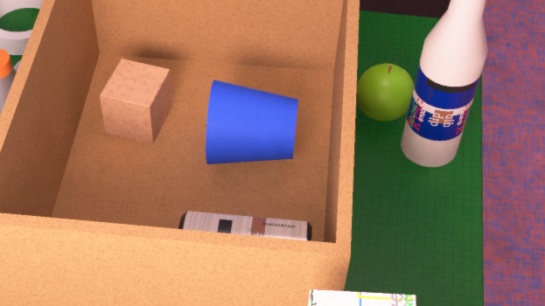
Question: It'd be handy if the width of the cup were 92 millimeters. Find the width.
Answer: 87 millimeters.

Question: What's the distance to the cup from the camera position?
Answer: 865 millimeters.

